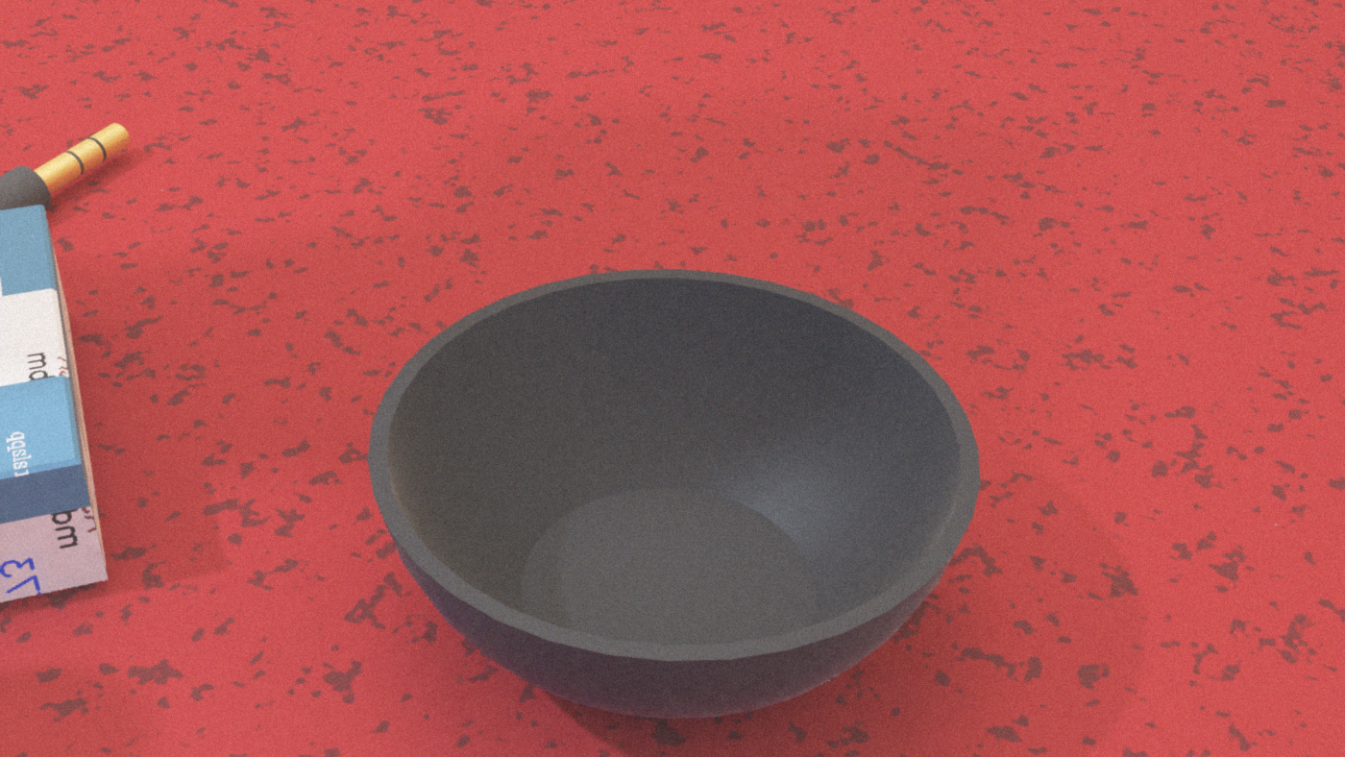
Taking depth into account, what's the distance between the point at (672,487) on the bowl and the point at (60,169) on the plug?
17.5 cm

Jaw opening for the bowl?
9.4 cm

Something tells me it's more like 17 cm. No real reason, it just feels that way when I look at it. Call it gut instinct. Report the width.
9.4 cm

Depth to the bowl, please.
31.6 cm

